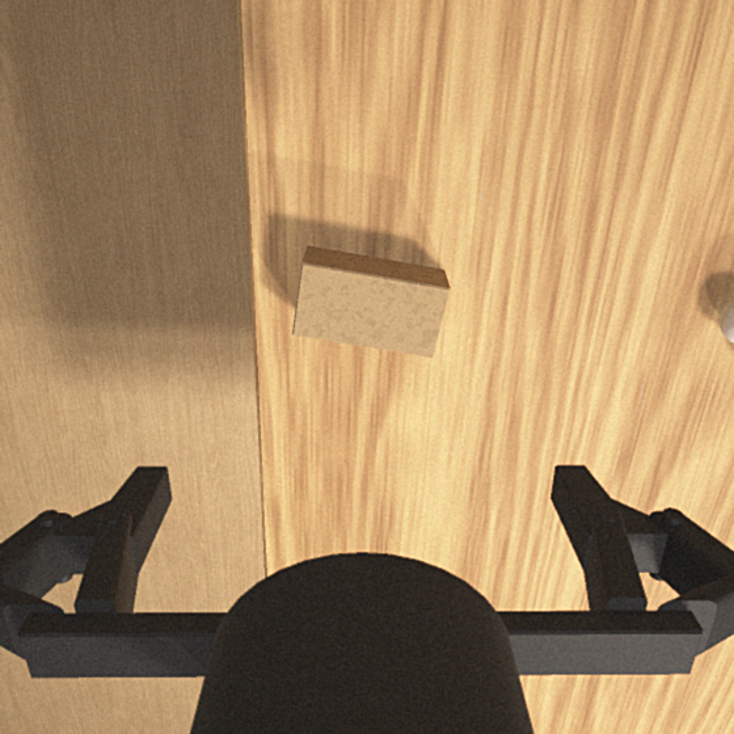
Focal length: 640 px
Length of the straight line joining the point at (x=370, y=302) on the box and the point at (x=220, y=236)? 34.4 in
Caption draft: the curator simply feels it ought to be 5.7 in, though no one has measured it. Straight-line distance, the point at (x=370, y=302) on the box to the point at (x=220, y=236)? 34.4 in
